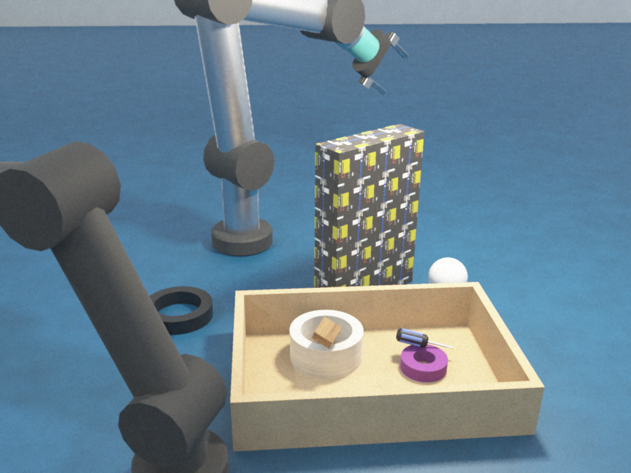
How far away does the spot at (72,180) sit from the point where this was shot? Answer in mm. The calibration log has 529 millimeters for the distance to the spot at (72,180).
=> 529 millimeters
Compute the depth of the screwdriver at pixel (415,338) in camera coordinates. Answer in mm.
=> 818 millimeters
